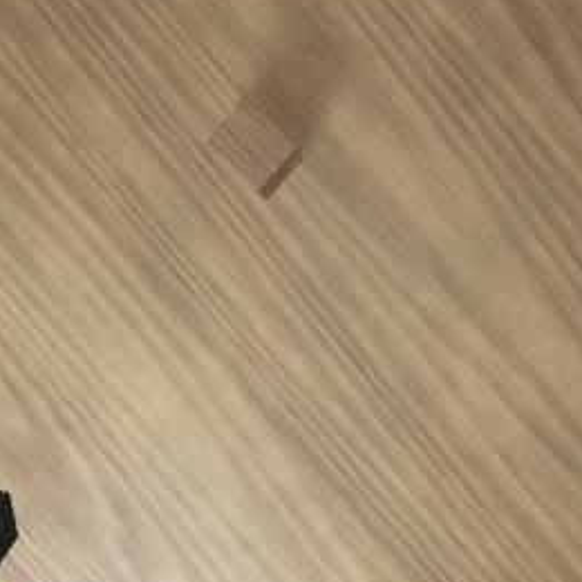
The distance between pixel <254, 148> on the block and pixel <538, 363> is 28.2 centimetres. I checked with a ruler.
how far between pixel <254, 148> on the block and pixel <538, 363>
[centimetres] I get 28.2 centimetres.
